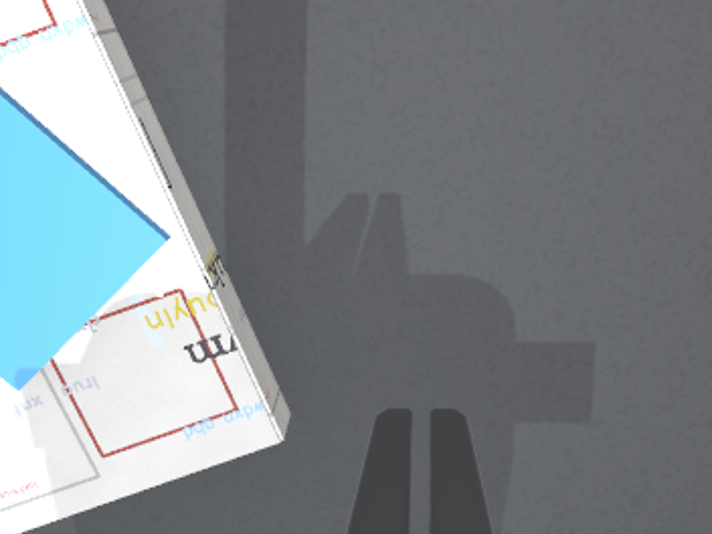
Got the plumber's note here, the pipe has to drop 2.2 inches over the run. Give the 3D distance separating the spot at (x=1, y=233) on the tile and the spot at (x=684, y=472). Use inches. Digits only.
8.5
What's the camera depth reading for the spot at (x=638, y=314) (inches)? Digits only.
10.1
